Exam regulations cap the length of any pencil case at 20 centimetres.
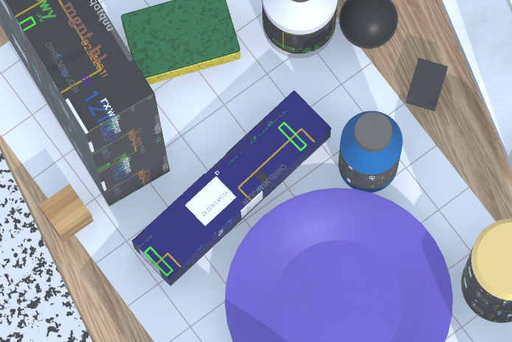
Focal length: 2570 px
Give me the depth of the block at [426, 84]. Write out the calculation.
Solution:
Actual span: about 3.9 cm
Endpoints: (420, 106), (433, 62)
Span in the image = sqrt((433 - 420)^2 + (106 - 62)^2) = 46 px
Distance = focal length * actual span / span in the image = 2570 * 3.9 / 46 = 217.9 cm
